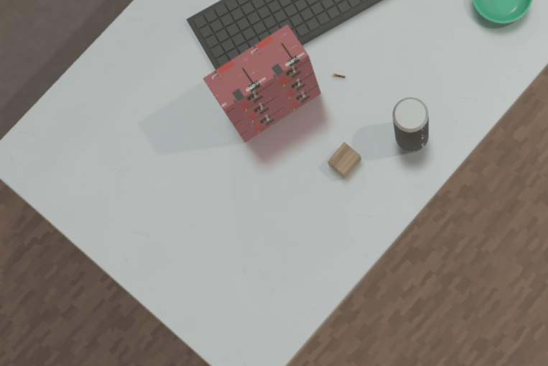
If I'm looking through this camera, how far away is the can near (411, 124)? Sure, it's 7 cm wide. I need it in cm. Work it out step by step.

Real size = 7.0 cm (as stated)
Edges: (393, 124), (428, 124)
Size in pixels = 428 − 393 = 35 px
Focal length ≈ 1230 px
Depth = focal length × real size ÷ size in pixels = 1230 × 7.0 ÷ 35 = 246.0 cm
